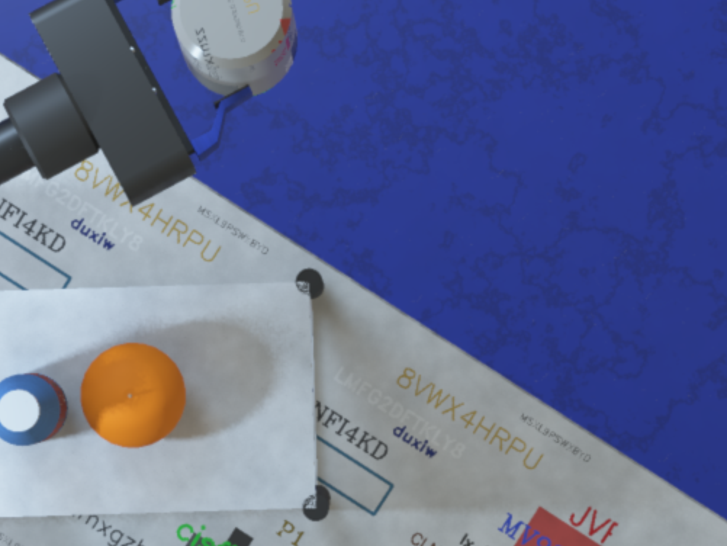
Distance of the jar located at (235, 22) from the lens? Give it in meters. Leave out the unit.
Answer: 2.69
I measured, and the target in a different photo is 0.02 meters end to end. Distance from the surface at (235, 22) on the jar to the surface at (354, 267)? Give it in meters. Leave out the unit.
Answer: 1.3
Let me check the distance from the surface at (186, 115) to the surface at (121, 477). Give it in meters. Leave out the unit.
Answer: 1.12
